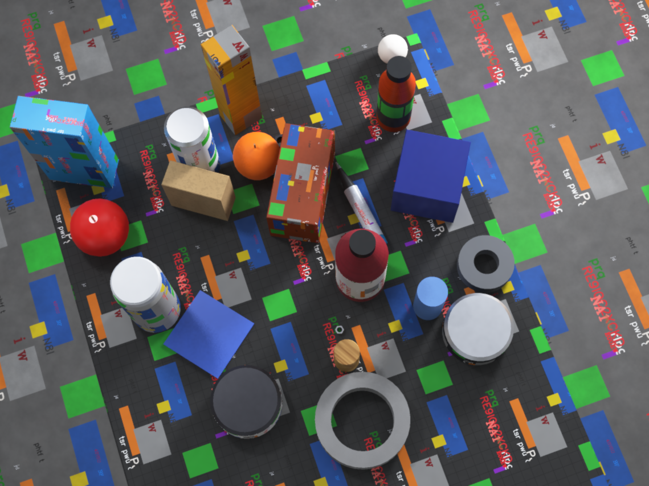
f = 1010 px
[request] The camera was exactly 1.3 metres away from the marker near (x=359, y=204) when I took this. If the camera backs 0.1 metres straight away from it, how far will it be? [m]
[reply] 1.4 metres
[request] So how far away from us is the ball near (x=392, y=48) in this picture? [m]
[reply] 1.34 metres
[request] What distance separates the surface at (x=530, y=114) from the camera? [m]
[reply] 2.24 metres
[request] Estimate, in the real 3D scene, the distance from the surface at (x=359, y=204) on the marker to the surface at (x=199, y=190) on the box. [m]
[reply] 0.21 metres
